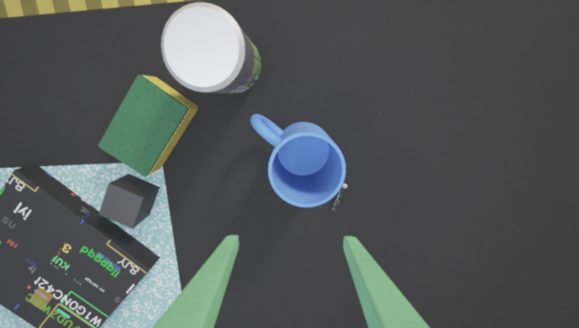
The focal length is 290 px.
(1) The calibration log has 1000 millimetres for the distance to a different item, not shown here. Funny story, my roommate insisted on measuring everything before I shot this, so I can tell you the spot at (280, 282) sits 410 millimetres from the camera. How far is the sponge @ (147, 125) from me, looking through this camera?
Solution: The depth is 321 millimetres.
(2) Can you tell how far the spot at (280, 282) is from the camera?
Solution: Depth: 410 millimetres.
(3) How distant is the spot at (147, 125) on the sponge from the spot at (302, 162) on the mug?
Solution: Straight line: 185 millimetres.
